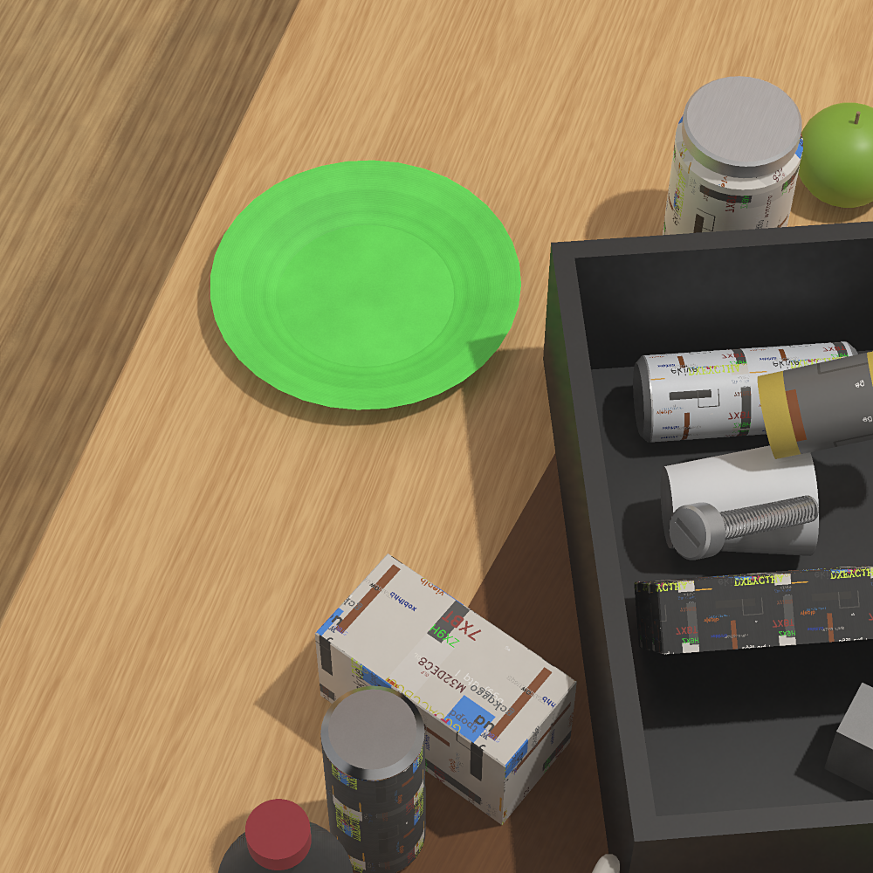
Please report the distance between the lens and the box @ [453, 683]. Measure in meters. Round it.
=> 1.25
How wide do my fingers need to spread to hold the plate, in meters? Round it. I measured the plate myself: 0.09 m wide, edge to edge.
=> 0.09
